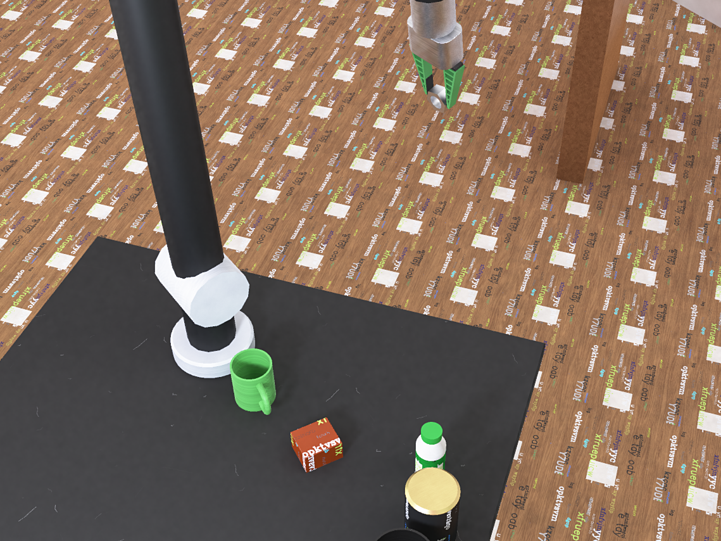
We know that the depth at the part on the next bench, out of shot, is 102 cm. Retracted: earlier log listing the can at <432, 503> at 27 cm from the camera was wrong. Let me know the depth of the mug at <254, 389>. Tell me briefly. Looks like 154 cm.
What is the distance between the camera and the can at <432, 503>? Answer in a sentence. That's 132 cm.
